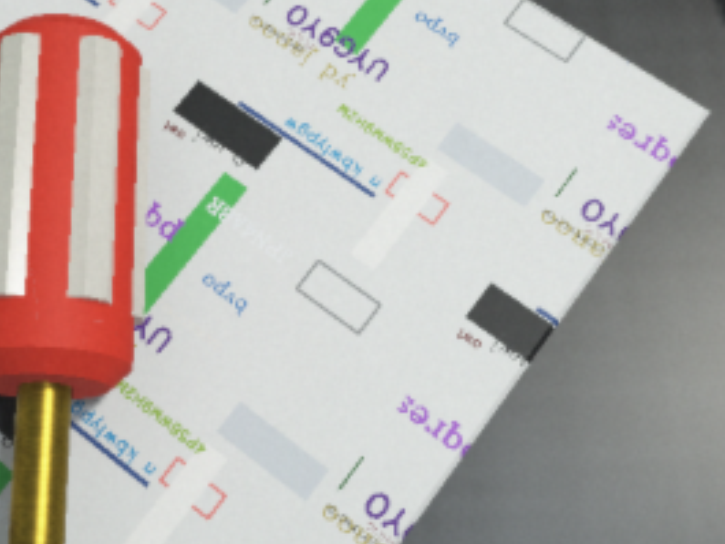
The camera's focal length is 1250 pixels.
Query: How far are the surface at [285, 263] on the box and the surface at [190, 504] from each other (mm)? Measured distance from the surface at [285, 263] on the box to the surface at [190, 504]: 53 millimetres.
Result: 53 millimetres
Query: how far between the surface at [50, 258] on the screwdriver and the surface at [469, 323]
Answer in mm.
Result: About 88 millimetres
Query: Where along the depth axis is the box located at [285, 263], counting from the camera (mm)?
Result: About 263 millimetres
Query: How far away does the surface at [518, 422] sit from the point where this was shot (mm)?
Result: About 290 millimetres
